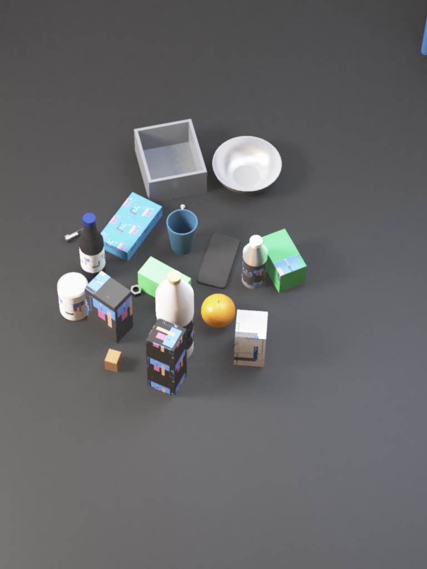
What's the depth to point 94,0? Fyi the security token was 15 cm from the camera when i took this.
about 467 cm
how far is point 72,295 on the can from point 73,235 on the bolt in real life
about 26 cm
